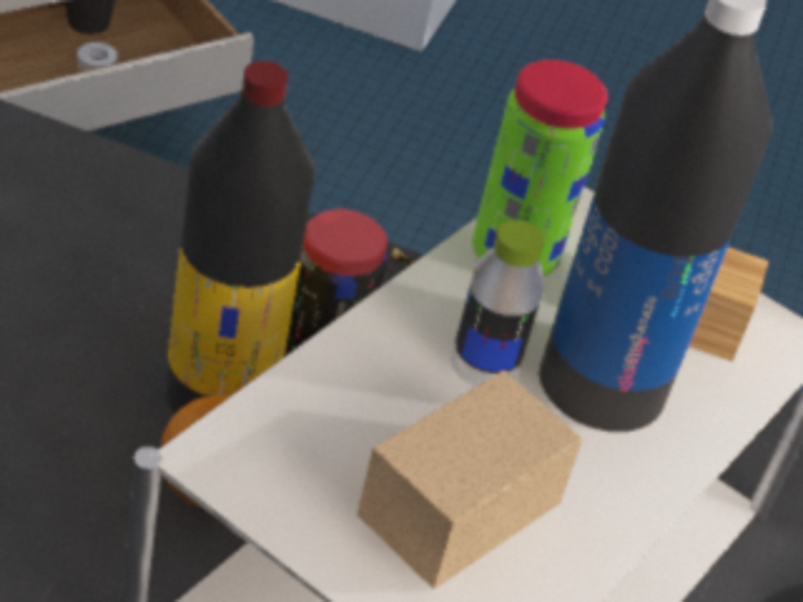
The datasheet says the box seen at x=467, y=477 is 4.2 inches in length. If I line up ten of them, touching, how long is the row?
42 inches
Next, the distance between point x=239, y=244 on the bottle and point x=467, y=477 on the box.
about 9.6 inches
